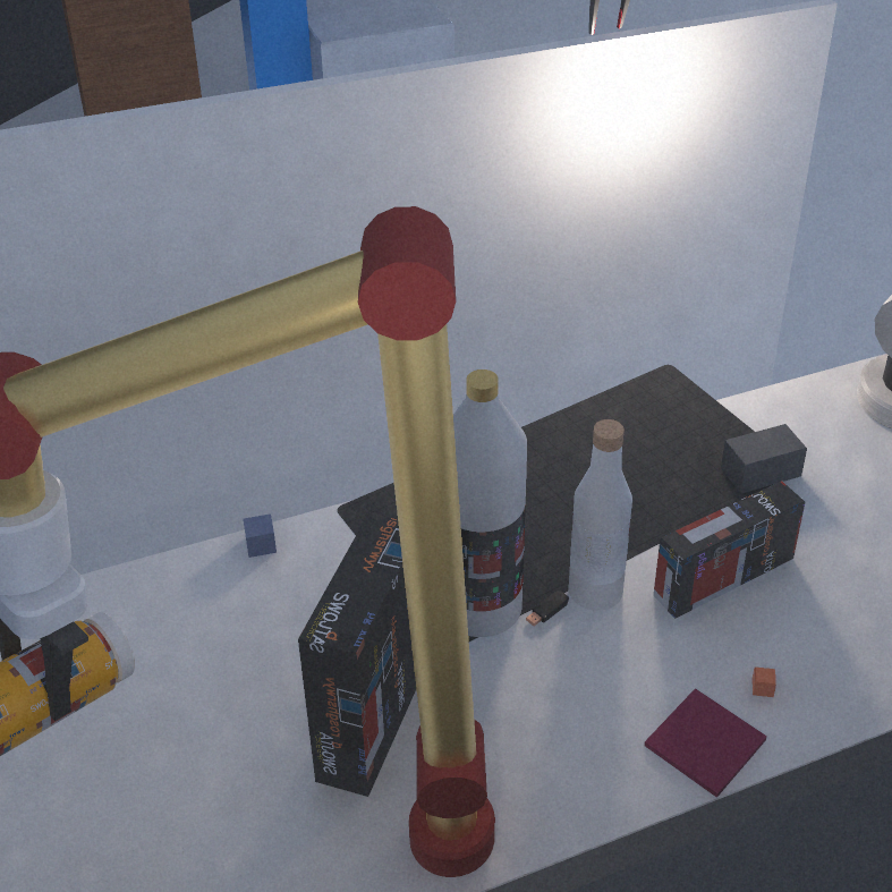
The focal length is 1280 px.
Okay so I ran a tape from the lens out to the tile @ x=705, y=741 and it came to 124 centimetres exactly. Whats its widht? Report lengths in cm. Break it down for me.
Distance from the camera = 124.0 cm (as stated)
Opposite edges: (669, 715), (741, 766)
Size in the image = √((741 - 669)² + (766 - 715)²) = 88 px
Actual size = distance from the camera × size in the image / focal length = 124.0 × 88 / 1280 = 8.5 cm
